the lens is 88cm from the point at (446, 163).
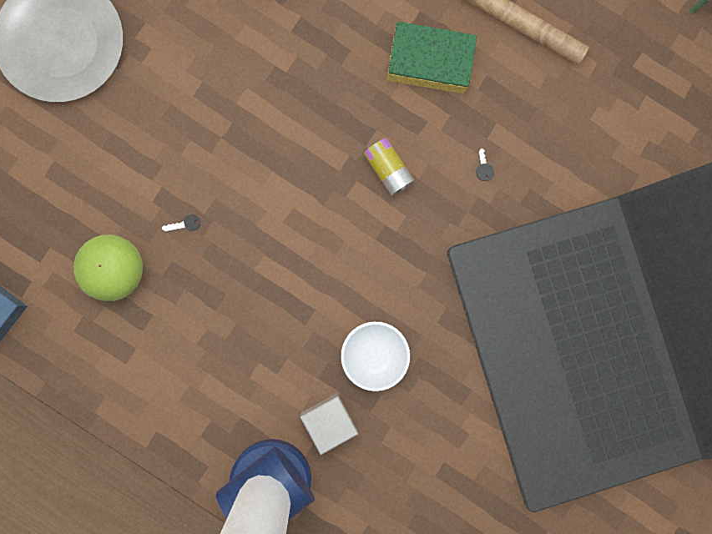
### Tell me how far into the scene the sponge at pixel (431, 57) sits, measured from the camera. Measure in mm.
856

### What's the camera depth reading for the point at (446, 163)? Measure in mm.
880

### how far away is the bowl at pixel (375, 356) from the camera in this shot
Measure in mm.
860

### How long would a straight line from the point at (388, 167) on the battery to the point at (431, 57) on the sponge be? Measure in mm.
123

